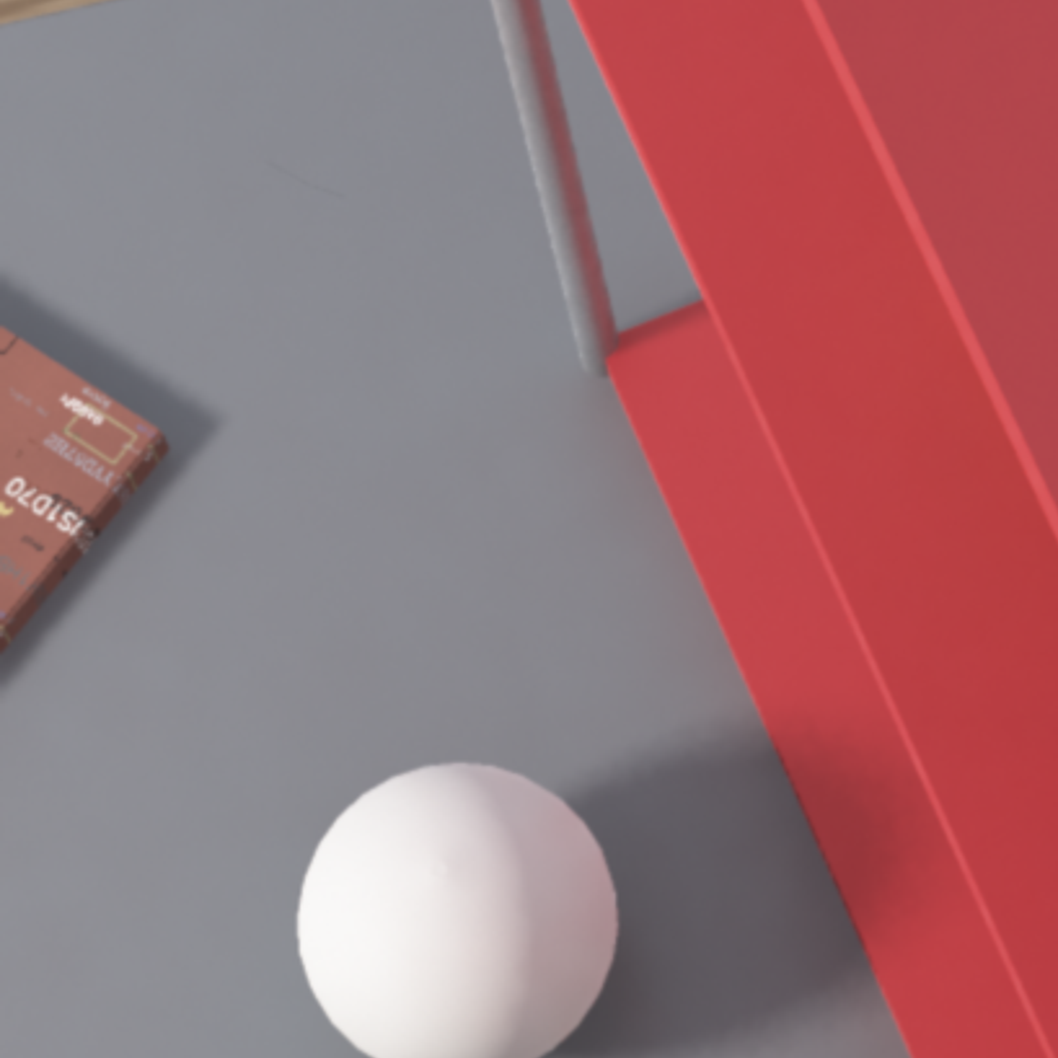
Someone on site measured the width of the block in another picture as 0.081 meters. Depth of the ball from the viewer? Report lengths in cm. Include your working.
Actual size ≈ 6.9 cm
Opposite edges: (345, 1034), (569, 810)
Size in pixels = √((569 − 345)² + (1034 − 810)²) = 317 px
Focal length ≈ 5620 px
Depth = focal length × actual size ÷ size in pixels = 5620 × 6.9 ÷ 317 = 122.3 cm
